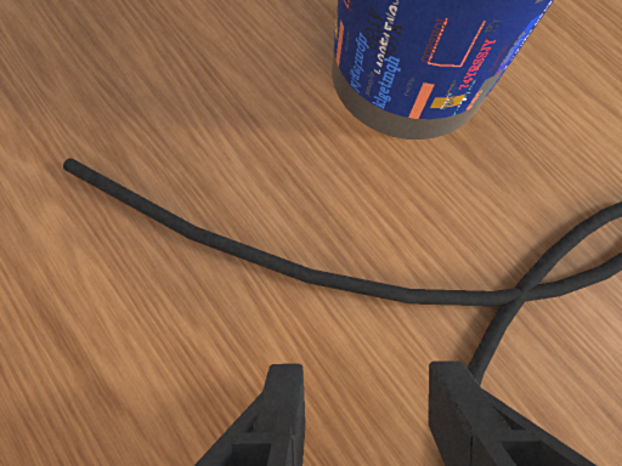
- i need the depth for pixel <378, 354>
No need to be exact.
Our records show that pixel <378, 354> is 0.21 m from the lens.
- 0.21 m.
